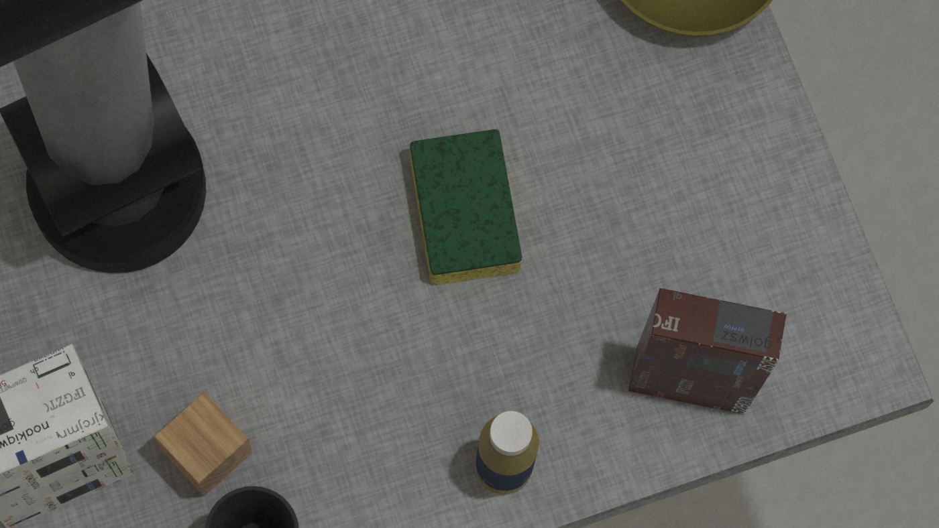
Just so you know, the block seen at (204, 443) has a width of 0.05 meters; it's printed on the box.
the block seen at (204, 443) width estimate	0.05 meters.
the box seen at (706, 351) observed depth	1.55 meters.
